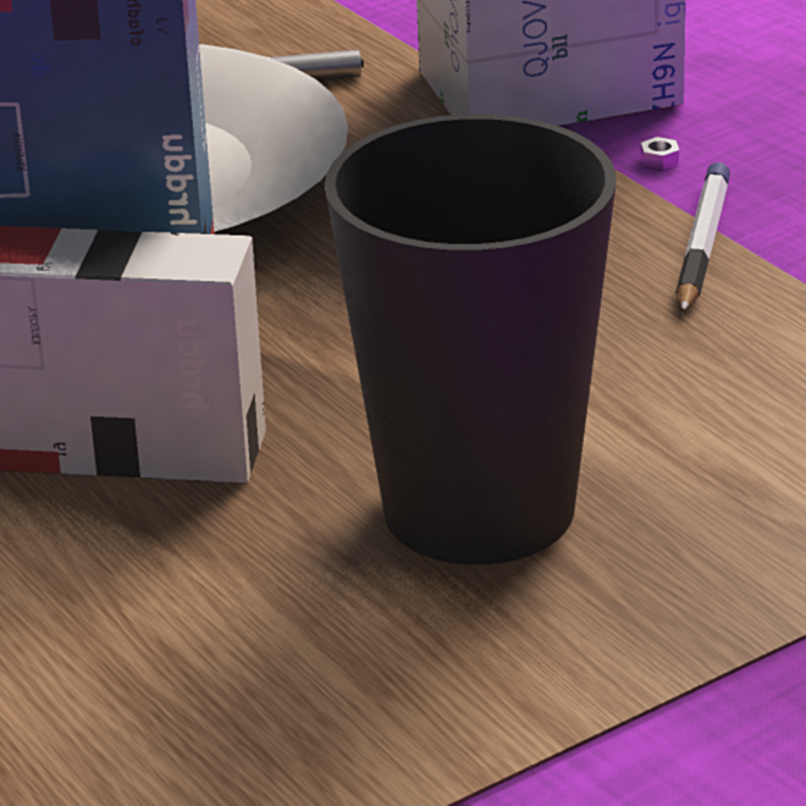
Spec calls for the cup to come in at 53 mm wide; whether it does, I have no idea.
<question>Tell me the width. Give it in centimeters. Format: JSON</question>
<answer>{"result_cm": 6.9}</answer>
